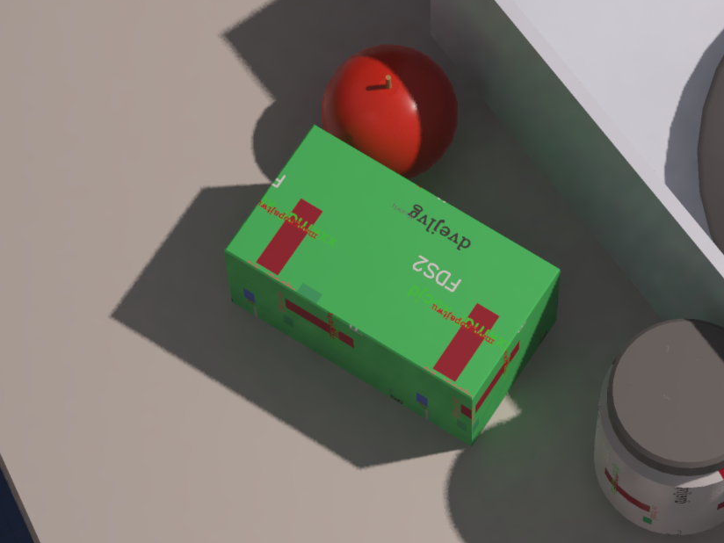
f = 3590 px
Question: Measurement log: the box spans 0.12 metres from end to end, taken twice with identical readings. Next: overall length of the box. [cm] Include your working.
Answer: Real size ~ 12.0 cm (your figure)
So the length is 12.0 cm.
